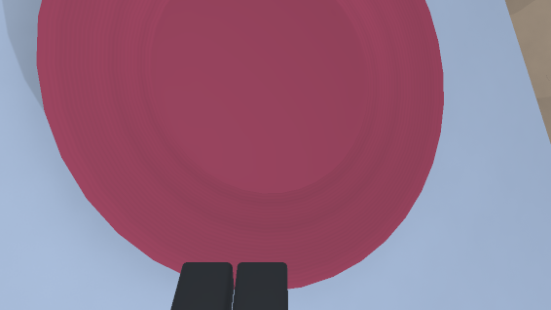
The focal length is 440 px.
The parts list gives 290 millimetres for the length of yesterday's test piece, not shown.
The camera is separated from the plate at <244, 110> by 245 millimetres.
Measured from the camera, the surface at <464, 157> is 323 millimetres away.
